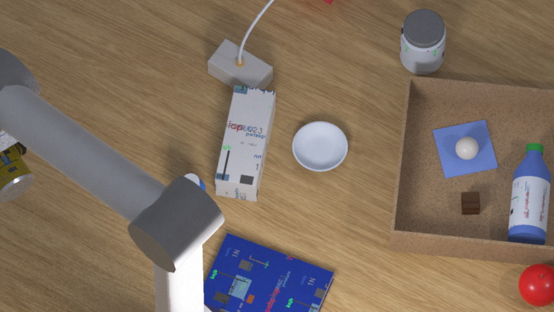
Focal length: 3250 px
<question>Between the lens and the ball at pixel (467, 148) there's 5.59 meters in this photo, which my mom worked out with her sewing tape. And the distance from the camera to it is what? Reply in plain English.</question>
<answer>The range from the camera to the ball at pixel (467, 148) is 5.59 meters.</answer>
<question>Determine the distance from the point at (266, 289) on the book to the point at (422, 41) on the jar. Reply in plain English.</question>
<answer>The Euclidean distance from the point at (266, 289) on the book to the point at (422, 41) on the jar measures 0.51 meters.</answer>
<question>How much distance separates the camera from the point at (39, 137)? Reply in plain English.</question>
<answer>Relative to the camera, the point at (39, 137) sits at a depth of 4.98 meters.</answer>
